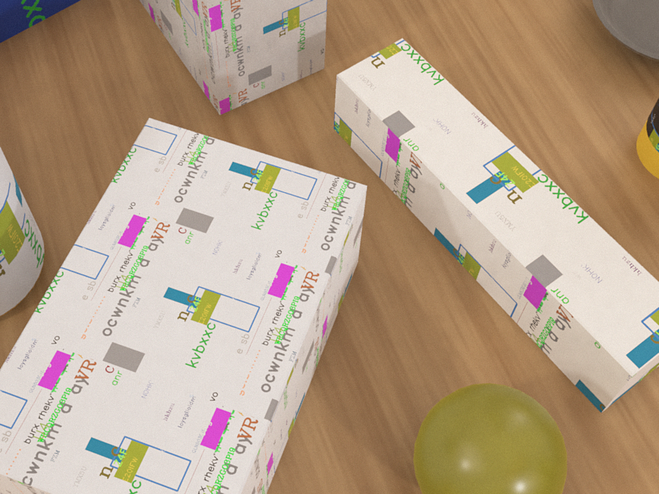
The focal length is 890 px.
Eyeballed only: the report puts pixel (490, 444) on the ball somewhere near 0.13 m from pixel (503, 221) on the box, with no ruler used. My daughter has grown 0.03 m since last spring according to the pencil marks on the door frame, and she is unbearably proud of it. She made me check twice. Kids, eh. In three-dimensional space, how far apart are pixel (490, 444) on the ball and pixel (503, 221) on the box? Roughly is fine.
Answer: Approximately 0.1 m
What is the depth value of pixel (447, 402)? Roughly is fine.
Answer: Approximately 0.33 m
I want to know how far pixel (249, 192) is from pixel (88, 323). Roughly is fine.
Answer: Approximately 0.08 m
